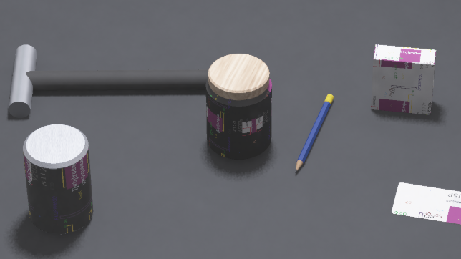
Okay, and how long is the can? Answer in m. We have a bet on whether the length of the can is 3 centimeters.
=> The longest visible dimension of the can is 0.13 m.
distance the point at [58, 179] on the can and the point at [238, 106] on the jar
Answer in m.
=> The direct distance between the point at [58, 179] on the can and the point at [238, 106] on the jar works out to 0.24 m.
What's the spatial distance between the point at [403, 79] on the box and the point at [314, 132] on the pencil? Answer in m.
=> The point at [403, 79] on the box and the point at [314, 132] on the pencil are 0.12 m apart.
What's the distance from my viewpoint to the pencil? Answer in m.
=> The pencil sits 2.39 m from the camera.
